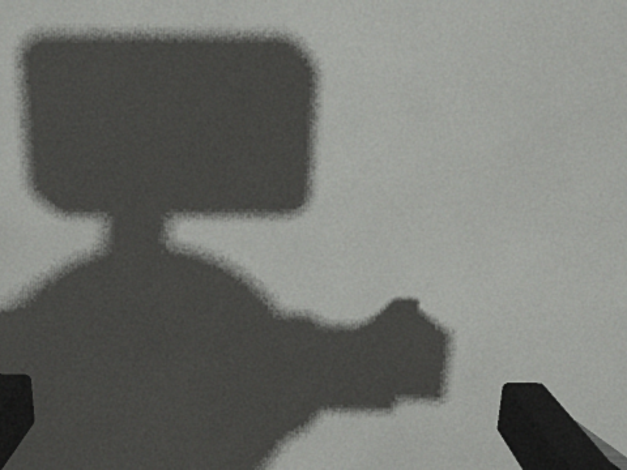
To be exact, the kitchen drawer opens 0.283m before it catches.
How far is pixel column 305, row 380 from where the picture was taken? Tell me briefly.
Measured from the camera, pixel column 305, row 380 is 0.165m away.
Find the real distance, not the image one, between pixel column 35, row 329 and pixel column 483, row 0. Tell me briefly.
The direct distance between pixel column 35, row 329 and pixel column 483, row 0 works out to 0.136m.
